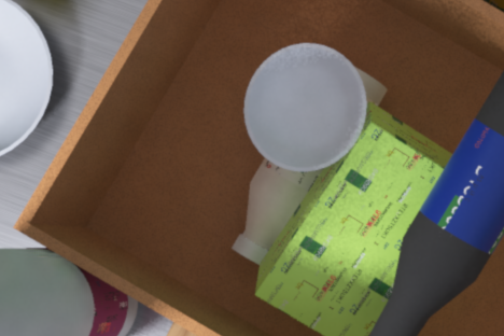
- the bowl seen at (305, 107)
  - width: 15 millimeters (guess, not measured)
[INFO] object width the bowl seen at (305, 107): 92 millimeters
